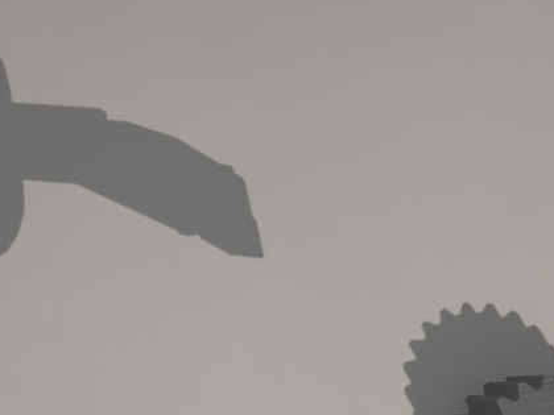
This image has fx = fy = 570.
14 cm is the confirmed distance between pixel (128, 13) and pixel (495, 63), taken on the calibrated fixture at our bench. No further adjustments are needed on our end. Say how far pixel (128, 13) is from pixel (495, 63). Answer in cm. 14
